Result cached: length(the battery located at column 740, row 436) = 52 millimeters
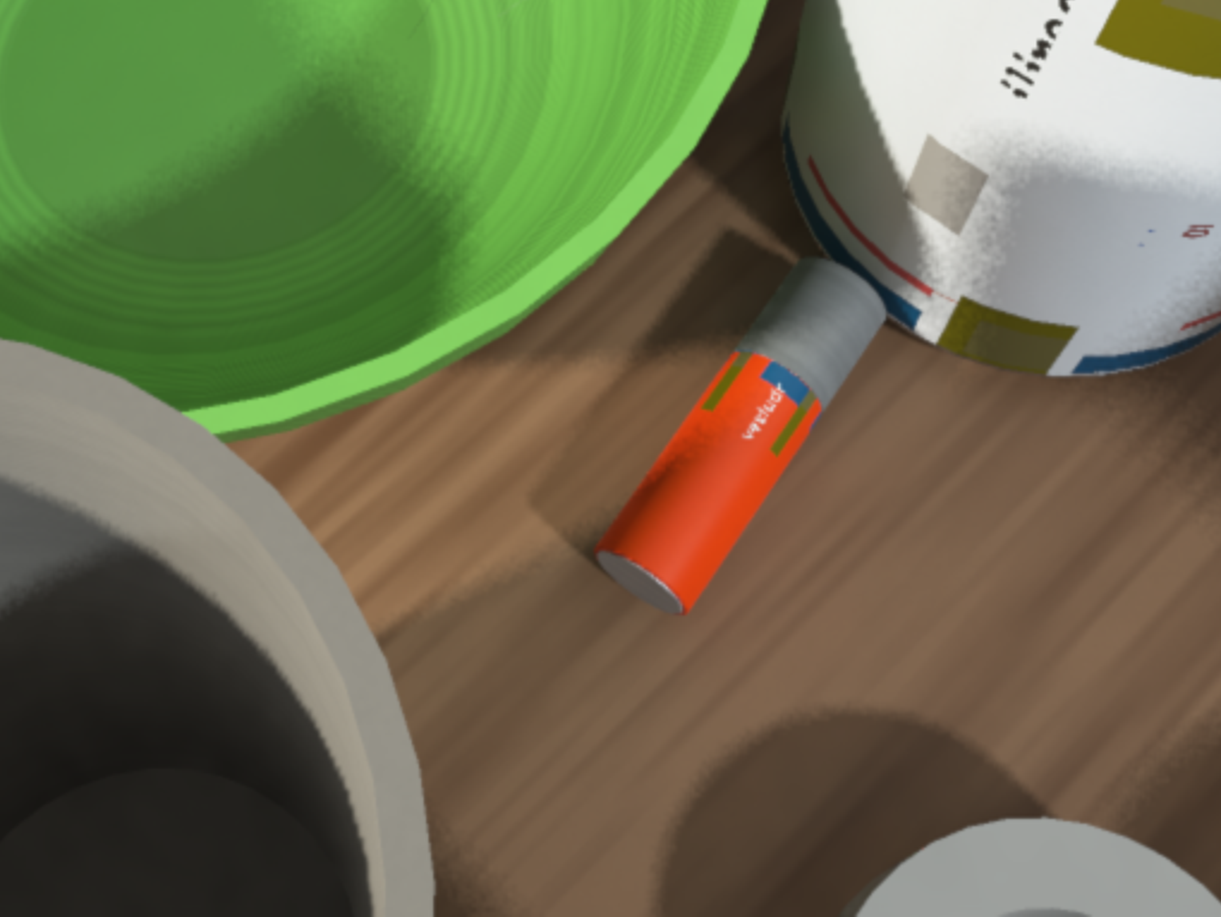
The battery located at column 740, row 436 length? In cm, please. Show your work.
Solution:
Actual size = 5.2 cm (given)
Answer: 5.2 cm
